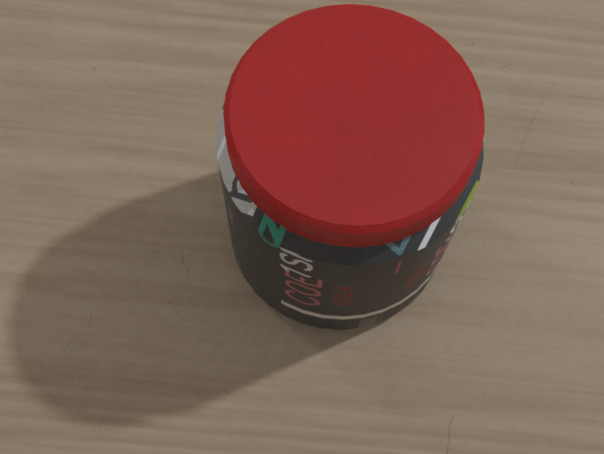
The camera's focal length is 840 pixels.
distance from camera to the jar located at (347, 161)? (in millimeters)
around 256 mm

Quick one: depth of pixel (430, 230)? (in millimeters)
around 266 mm

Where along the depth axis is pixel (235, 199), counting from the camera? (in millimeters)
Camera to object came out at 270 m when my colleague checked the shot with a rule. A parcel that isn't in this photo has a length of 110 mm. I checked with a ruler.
It looks closer to 271 mm, so I'd double-check that 270 m.

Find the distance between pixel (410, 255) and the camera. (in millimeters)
around 267 mm

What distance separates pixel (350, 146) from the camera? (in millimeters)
around 258 mm

